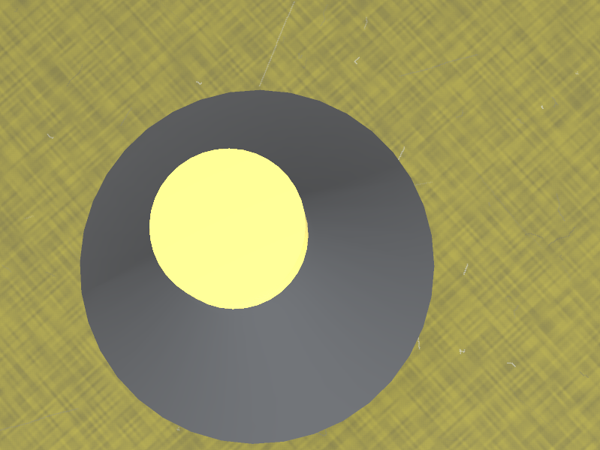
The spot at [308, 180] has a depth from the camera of 30 centimetres.
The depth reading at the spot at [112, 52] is 59.1 centimetres.
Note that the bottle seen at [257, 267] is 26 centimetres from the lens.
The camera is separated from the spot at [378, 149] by 33.5 centimetres.
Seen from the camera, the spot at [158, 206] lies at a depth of 26.2 centimetres.
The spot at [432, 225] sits 56.7 centimetres from the camera.
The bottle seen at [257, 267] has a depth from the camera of 26 centimetres.
